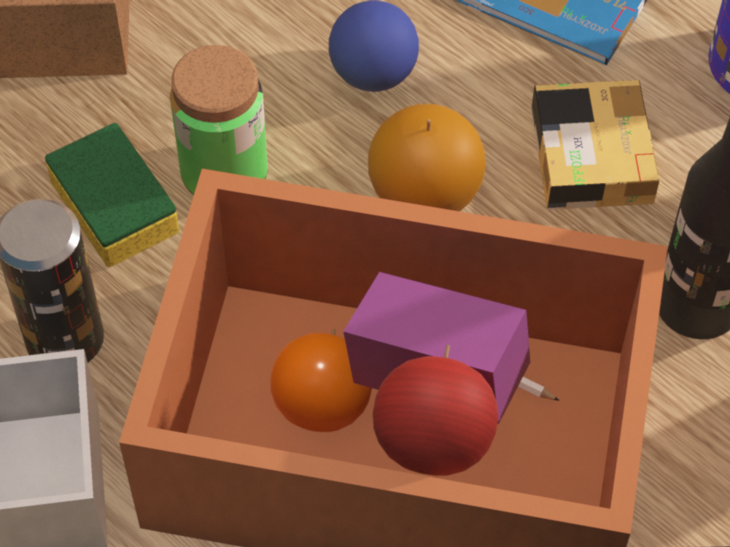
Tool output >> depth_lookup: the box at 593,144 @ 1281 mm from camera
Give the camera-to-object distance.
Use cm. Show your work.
Distance = 128.1 cm (your figure)
There's nothing to calculate: the depth is 128.1 cm.
